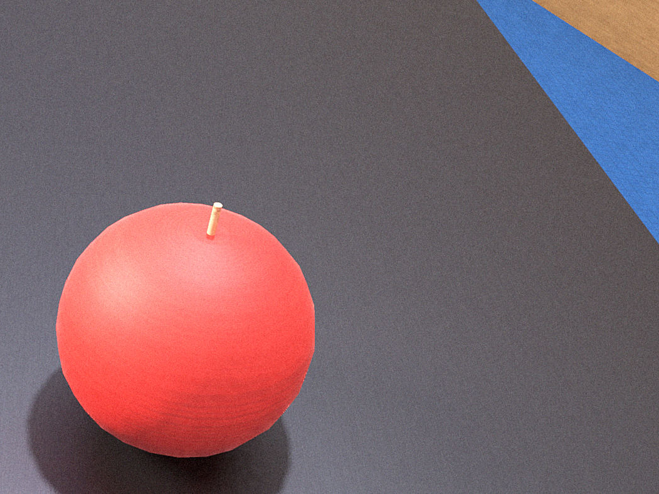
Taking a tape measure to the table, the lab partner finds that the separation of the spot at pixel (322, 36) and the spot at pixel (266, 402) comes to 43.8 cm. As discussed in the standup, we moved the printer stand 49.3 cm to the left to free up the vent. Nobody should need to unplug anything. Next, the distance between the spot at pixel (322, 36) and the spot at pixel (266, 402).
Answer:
That's given as 43.8 cm.
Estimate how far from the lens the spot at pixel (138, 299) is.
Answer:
The camera is 30.3 cm from the spot at pixel (138, 299).
